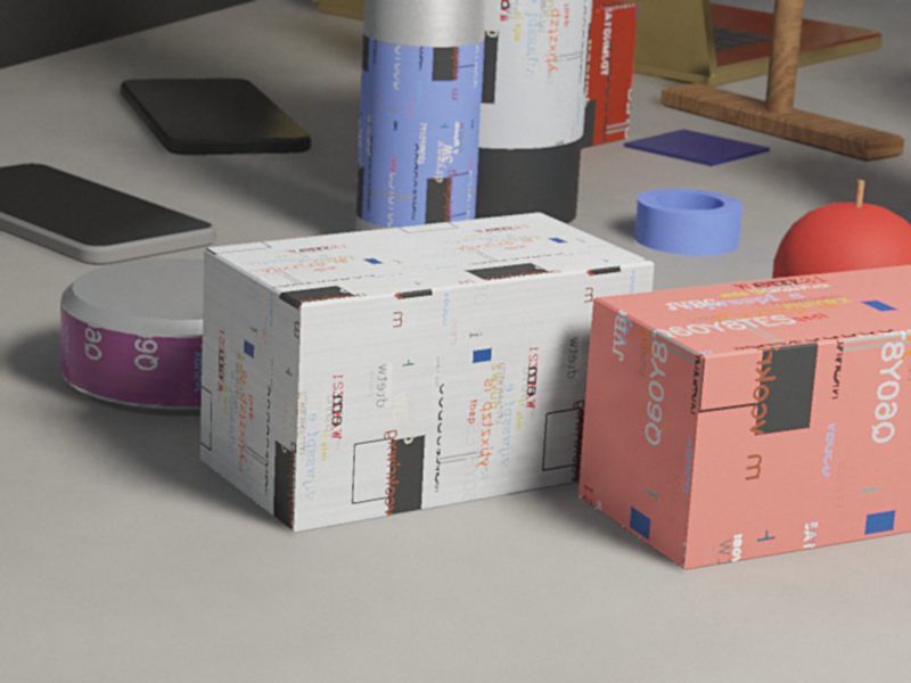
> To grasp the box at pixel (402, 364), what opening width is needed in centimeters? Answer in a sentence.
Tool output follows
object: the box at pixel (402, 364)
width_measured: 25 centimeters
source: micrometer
The width across the box at pixel (402, 364) works out to 25 centimeters.
